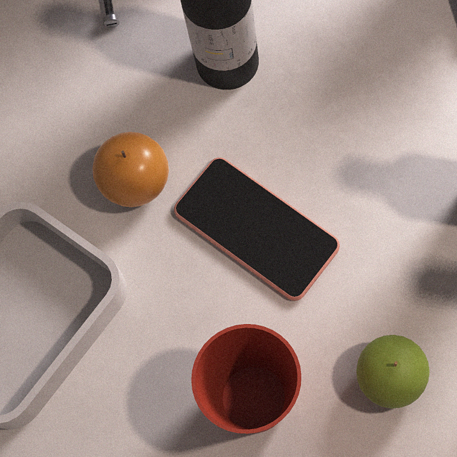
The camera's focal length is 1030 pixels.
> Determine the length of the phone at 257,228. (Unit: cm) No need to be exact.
14
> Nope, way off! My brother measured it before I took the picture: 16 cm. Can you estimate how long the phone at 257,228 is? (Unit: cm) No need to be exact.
16
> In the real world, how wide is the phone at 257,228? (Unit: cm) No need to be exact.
8
